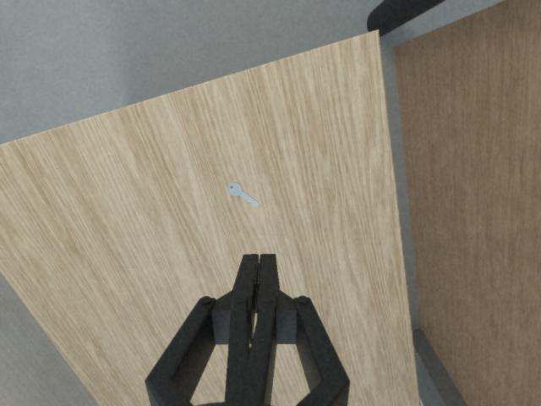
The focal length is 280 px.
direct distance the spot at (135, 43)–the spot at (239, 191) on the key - 37.4 inches
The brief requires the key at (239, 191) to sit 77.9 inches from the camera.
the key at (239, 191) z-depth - 15.2 inches
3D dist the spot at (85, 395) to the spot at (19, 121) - 43 inches
